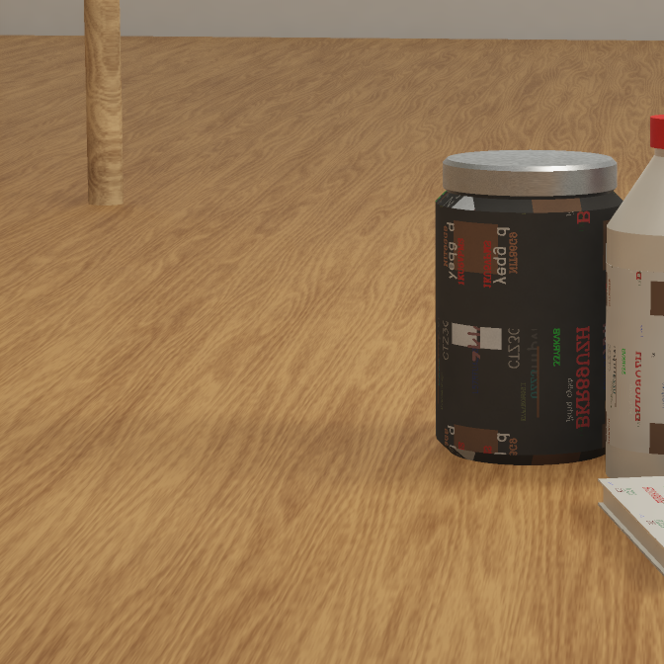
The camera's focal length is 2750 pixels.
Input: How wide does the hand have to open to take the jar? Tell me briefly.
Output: Something like 0.08m.
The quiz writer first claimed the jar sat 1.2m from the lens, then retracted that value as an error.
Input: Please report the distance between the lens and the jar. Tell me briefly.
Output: Depth: 1.22m.
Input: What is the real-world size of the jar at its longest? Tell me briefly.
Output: About 0.14m.
